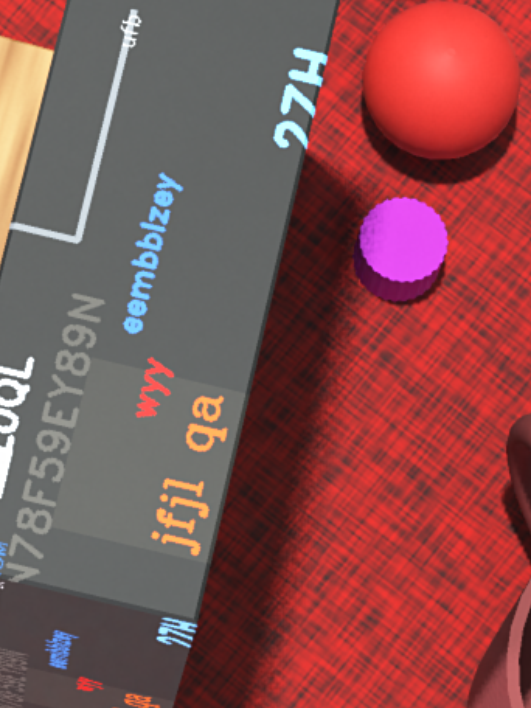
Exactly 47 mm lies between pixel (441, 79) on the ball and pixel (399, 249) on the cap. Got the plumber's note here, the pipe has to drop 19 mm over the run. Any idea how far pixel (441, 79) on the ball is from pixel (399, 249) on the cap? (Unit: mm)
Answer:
Straight line: 47 mm.
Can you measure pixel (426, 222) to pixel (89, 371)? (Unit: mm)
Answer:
I get 313 mm.
